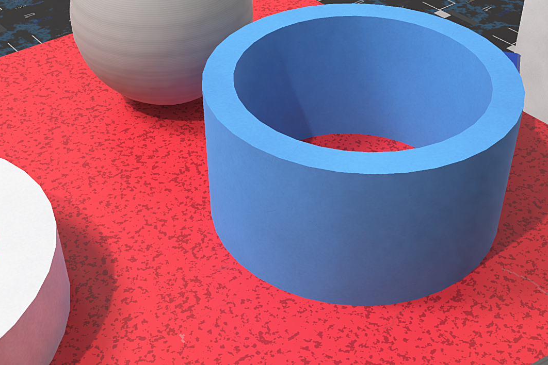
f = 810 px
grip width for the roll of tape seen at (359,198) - 8.7 cm
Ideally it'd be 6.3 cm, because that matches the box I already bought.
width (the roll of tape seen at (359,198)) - 8.7 cm
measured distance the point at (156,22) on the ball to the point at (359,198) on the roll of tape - 10.3 cm
